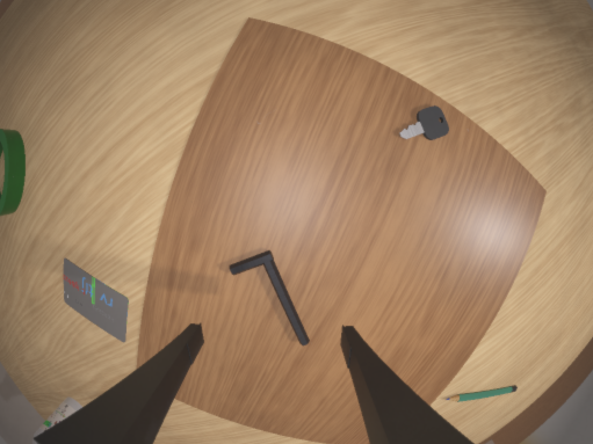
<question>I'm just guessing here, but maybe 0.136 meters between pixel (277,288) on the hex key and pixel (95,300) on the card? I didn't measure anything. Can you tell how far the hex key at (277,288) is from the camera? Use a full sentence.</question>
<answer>The distance from the camera to the hex key at (277,288) is 0.157 meters.</answer>
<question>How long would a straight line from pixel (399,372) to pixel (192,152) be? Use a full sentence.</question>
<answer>The direct distance between pixel (399,372) and pixel (192,152) works out to 0.239 meters.</answer>
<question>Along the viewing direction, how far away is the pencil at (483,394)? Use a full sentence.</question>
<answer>The pencil at (483,394) sits 0.183 meters from the camera.</answer>
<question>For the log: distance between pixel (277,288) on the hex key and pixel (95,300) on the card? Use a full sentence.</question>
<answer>As the crow flies, pixel (277,288) on the hex key to pixel (95,300) on the card is 0.172 meters.</answer>
